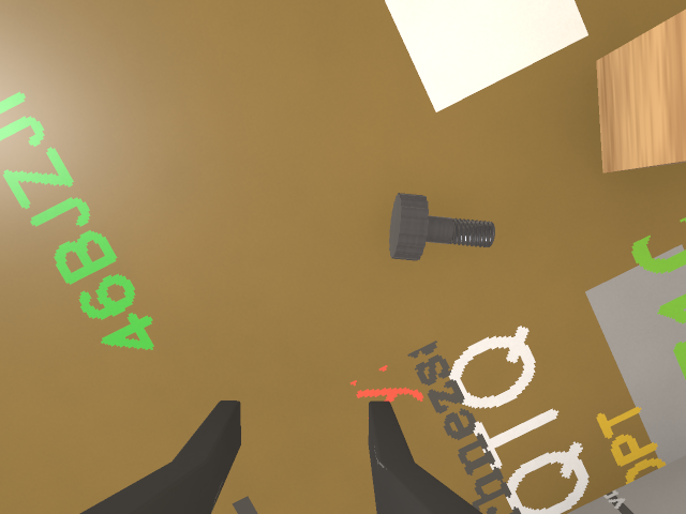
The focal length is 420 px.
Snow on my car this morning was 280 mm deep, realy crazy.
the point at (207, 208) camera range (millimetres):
129
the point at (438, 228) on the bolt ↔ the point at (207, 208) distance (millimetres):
70
